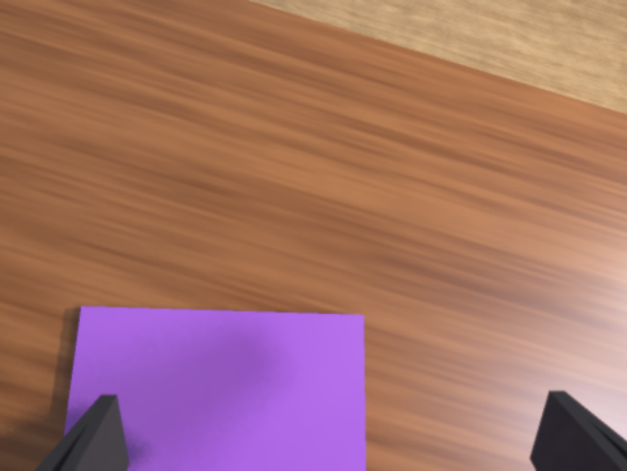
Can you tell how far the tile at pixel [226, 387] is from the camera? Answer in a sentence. Its depth is about 139 mm.
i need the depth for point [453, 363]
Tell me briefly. Depth: 154 mm.
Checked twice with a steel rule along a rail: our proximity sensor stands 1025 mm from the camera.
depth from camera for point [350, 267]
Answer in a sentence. That's 157 mm.
